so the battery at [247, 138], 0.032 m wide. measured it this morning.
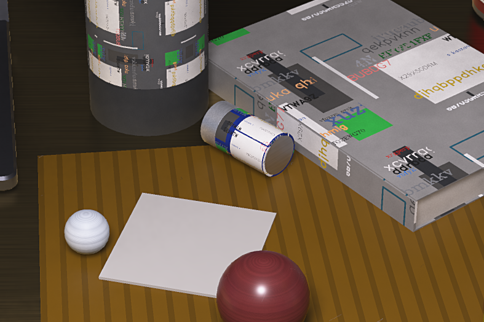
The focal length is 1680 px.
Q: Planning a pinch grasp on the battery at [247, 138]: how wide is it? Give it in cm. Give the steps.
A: True size = 3.2 cm (your figure)
So the width is 3.2 cm.
